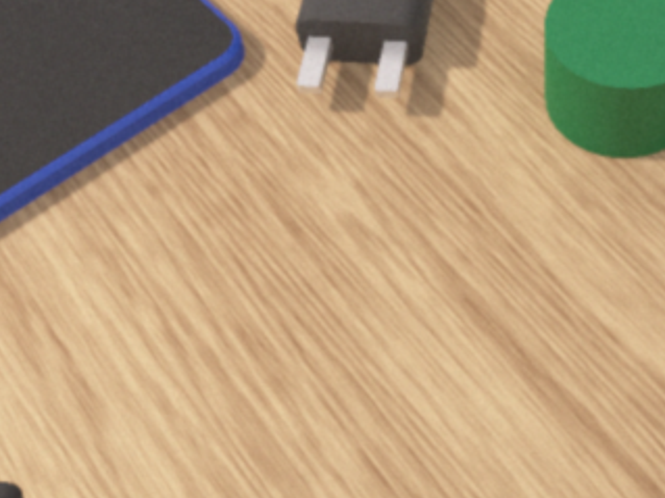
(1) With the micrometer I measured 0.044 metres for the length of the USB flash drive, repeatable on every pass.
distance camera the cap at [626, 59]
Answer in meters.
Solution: 0.286 metres.
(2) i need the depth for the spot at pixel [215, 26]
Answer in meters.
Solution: 0.345 metres.
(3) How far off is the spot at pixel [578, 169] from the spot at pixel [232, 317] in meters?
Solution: 0.1 metres.
